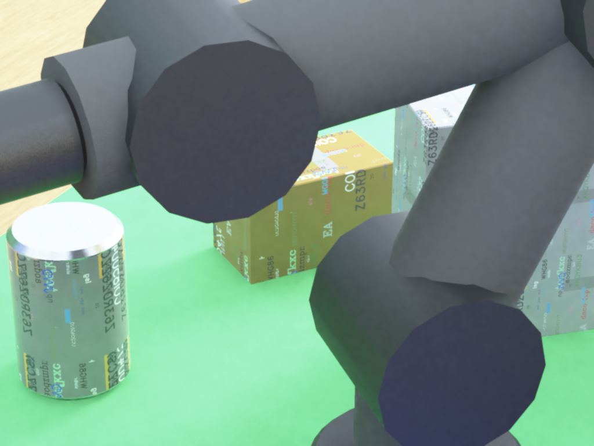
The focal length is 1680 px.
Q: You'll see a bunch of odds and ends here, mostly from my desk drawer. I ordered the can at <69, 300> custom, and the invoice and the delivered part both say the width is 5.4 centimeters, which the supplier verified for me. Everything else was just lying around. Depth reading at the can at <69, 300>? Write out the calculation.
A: Real span ~ 5.4 cm (your figure)
Edges: (11, 304), (127, 298)
Span in the image = sqrt((127 - 11)**2 + (304 - 298)**2) = 116 px
Distance from the camera = focal length * real span / span in the image = 1680 * 5.4 / 116 = 78.2 cm
